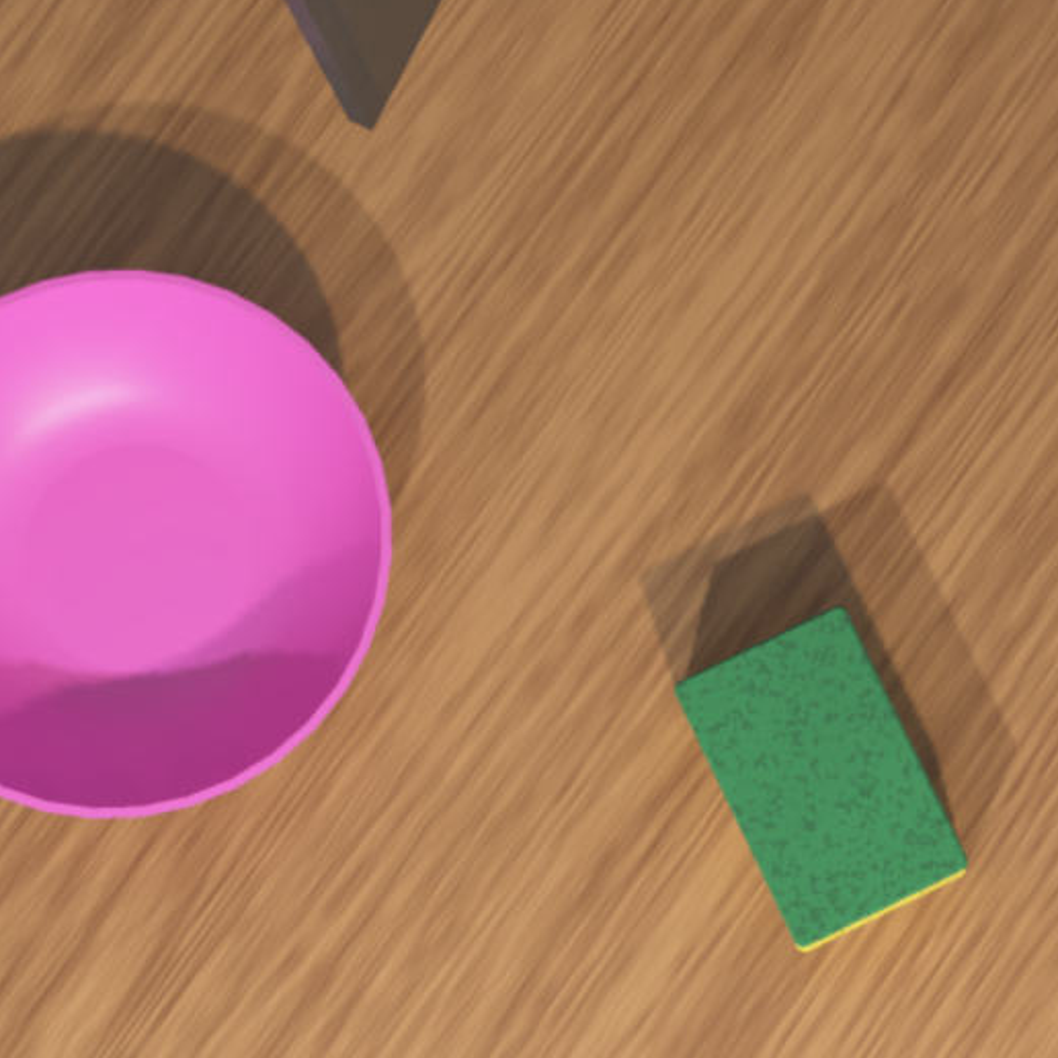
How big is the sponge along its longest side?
~0.09 metres.
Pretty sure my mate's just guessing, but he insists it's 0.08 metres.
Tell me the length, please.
~0.09 metres.
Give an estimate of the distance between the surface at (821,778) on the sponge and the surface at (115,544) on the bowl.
~0.24 metres.
